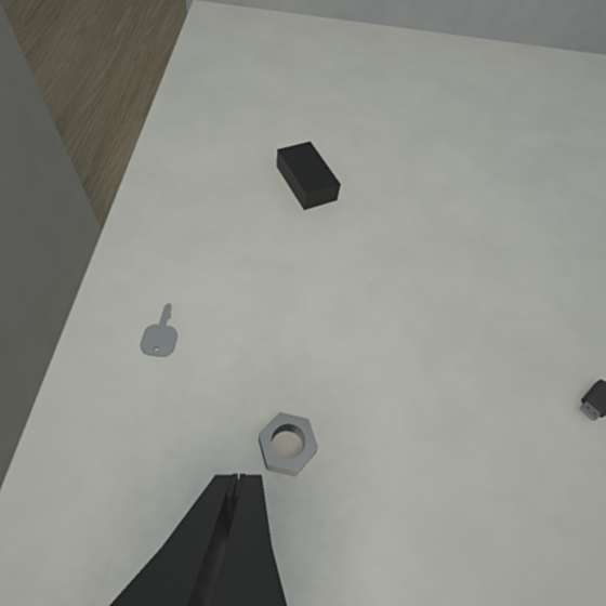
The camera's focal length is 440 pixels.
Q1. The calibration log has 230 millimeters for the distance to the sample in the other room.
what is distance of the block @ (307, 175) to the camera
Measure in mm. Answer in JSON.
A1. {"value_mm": 457}

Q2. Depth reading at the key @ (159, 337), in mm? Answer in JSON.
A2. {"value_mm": 368}

